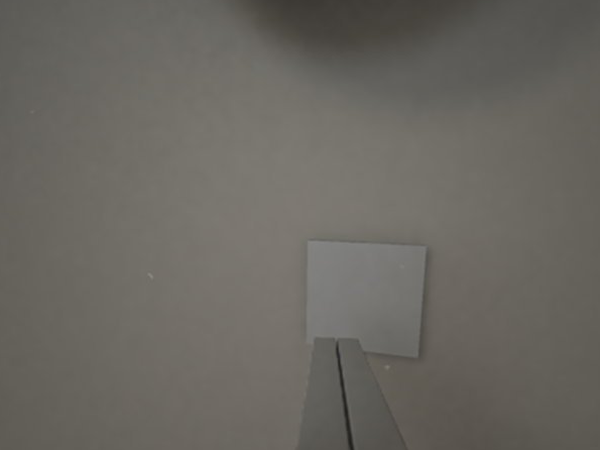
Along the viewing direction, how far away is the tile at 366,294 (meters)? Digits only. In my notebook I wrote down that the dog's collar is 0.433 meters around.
0.168
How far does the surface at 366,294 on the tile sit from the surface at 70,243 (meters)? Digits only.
0.214
